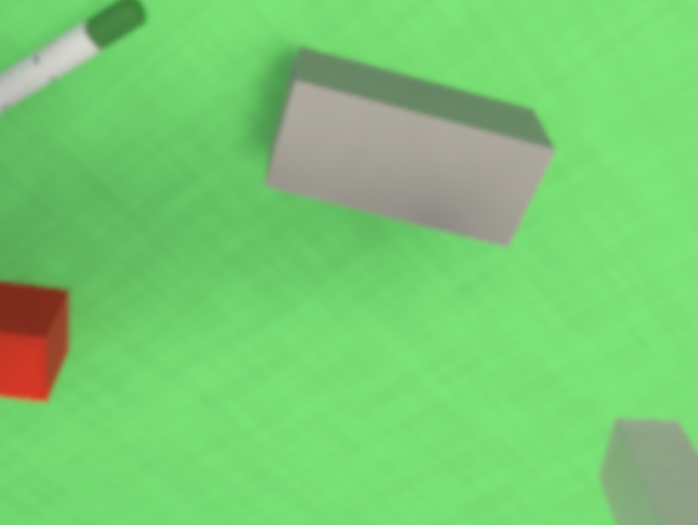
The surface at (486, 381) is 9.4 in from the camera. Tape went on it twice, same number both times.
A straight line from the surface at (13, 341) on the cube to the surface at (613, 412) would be 6.8 in long.
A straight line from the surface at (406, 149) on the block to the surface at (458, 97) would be 0.8 in long.
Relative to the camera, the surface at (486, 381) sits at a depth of 9.4 in.
